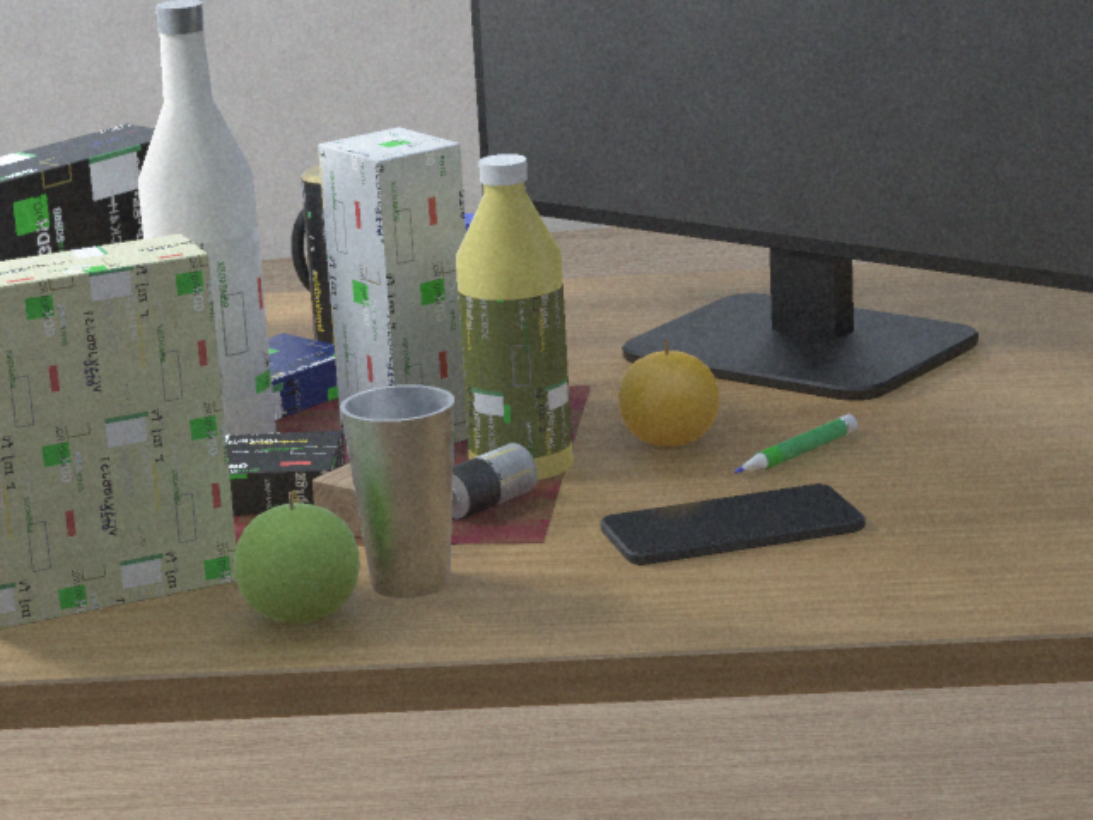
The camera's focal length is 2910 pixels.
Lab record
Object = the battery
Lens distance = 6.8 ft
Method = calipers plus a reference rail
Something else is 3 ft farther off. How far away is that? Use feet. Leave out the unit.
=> 9.8
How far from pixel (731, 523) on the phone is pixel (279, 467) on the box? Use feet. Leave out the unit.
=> 1.1
